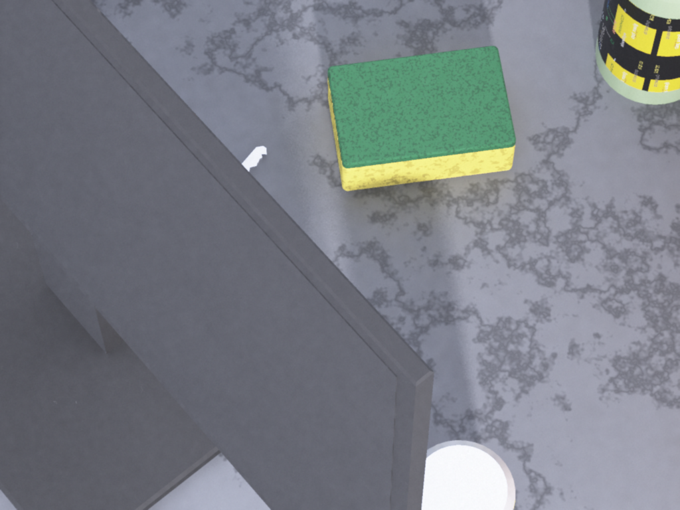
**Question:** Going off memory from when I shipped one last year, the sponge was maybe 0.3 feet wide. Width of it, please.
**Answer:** Roughly 0.2 feet

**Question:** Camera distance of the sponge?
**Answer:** Roughly 4.2 feet

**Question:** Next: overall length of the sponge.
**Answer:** Roughly 0.3 feet

